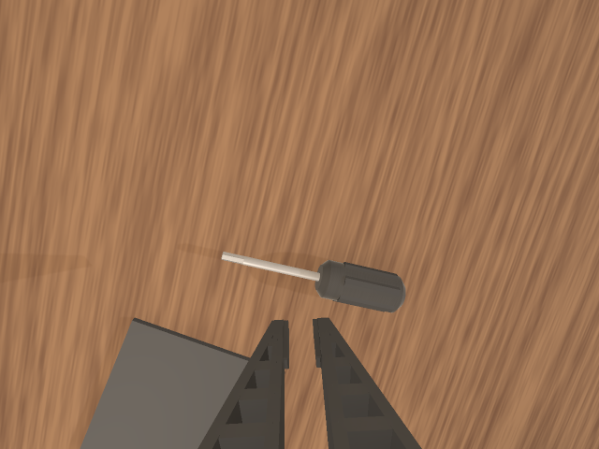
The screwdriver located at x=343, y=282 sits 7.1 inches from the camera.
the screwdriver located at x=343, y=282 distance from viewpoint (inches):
7.1
